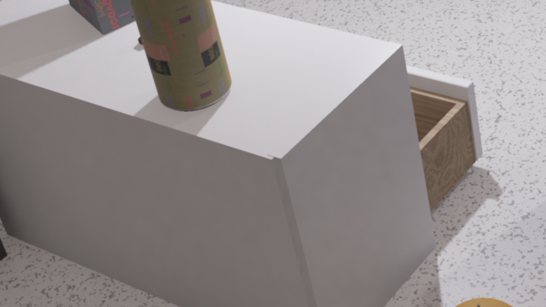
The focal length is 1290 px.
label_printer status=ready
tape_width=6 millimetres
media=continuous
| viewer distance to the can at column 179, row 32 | 1076 millimetres |
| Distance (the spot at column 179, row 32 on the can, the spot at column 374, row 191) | 237 millimetres |
